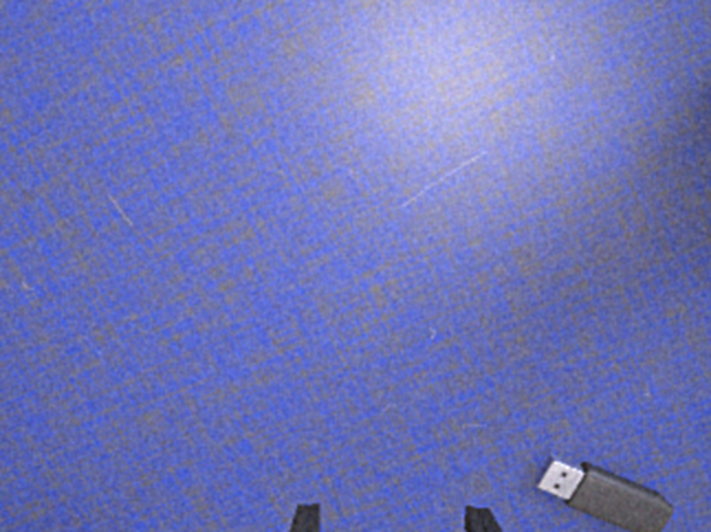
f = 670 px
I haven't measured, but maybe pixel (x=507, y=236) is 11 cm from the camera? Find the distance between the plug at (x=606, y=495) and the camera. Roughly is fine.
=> 25 cm
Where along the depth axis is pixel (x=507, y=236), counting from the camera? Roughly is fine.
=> 22 cm
